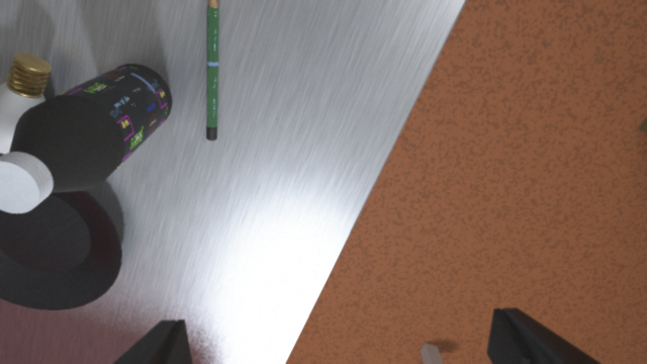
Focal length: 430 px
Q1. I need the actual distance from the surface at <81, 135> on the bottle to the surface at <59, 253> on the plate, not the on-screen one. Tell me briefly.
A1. That's roughly 0.258 meters.

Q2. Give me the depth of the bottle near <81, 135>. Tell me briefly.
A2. Estimated at 0.253 meters.

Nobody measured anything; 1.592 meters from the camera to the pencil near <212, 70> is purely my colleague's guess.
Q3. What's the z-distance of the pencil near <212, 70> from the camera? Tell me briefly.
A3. Roughly 0.366 meters from the viewpoint.

